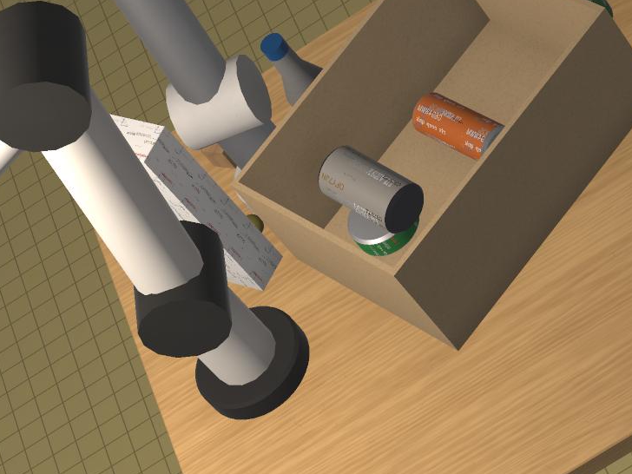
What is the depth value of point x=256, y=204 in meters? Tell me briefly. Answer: 3.46 m or so.
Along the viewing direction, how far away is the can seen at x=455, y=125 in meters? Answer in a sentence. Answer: It's about 3.51 m away.
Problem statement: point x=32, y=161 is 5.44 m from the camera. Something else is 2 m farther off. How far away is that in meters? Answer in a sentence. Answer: It works out to 7.44 m.
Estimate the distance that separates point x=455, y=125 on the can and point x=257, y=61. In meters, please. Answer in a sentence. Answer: I get 1.68 m.
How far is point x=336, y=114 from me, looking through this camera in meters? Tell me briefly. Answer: 3.68 m.
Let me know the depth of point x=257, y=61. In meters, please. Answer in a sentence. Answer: The camera is 5.29 m from point x=257, y=61.
